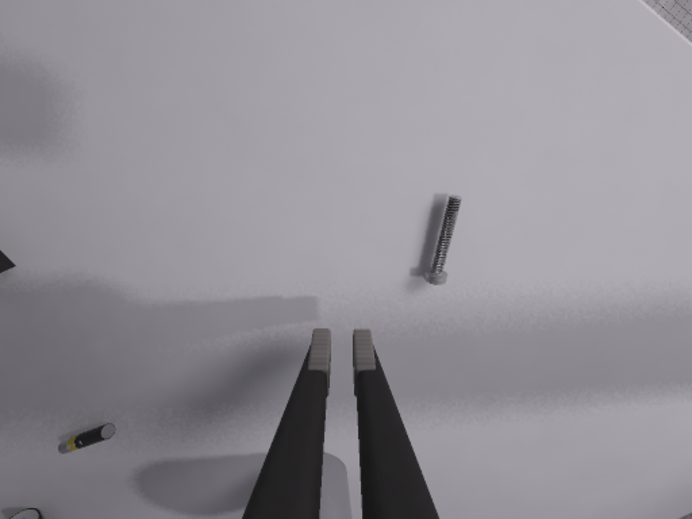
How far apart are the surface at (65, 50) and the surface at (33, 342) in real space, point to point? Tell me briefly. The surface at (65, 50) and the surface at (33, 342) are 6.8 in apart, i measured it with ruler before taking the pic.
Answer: Straight line: 6.8 in.
